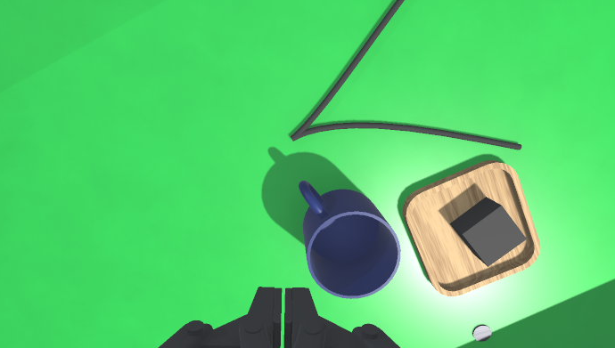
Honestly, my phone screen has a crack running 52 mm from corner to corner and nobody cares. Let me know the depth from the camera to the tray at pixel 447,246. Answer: ~462 mm
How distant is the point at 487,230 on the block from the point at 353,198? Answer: ~152 mm
